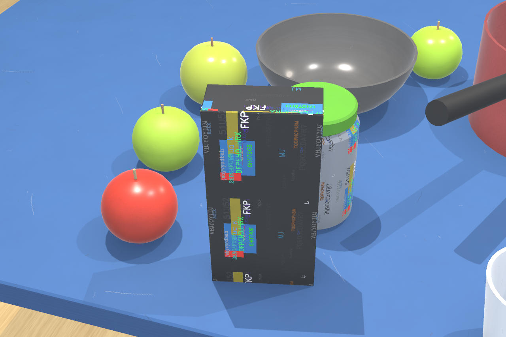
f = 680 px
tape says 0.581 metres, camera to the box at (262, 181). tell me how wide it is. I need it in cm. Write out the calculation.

Depth = 58.1 cm (as stated)
Opposite edges: (205, 181), (319, 186)
Size in pixels = √((319 − 205)² + (186 − 181)²) = 114 px
Real size = depth × size in pixels / focal length = 58.1 × 114 / 680 = 9.7 cm
